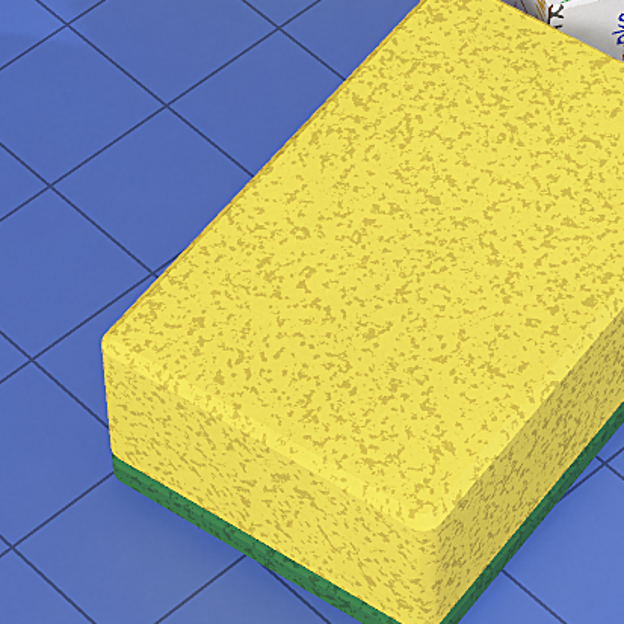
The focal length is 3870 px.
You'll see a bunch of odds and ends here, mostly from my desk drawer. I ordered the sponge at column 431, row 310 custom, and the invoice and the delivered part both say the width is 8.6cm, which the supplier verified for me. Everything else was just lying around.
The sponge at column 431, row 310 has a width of 8.6cm.
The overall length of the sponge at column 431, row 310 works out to 12.4cm.
